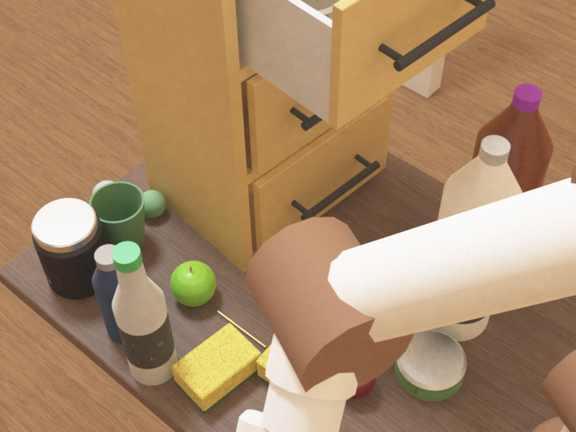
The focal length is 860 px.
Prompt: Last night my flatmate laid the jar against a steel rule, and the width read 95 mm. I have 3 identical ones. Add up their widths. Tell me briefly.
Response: It works out to 285 mm.

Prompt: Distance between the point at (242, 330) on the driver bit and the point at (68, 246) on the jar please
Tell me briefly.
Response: It comes to 271 mm.

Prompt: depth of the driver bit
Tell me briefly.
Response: 1243 mm.

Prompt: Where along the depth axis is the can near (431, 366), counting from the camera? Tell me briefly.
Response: The depth is 1161 mm.

